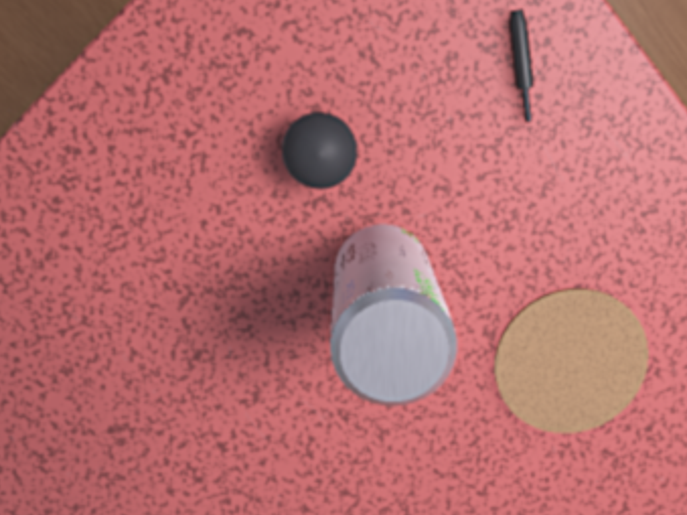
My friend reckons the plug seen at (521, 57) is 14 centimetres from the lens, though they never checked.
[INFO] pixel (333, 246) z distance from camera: 44.3 centimetres
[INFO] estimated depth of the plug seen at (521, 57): 40.7 centimetres
